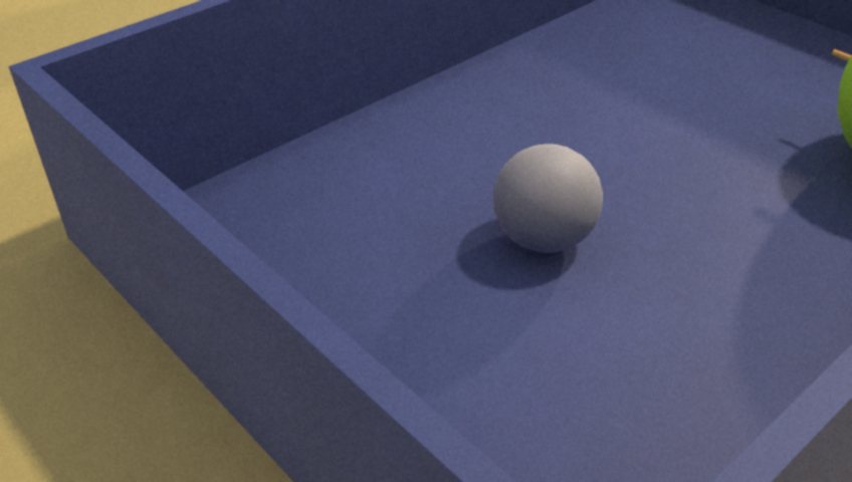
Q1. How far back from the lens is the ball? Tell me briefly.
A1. Estimated at 31cm.

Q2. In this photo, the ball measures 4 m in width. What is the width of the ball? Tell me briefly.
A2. That 4 m doesn't fit this picture. I'd estimate 4cm.

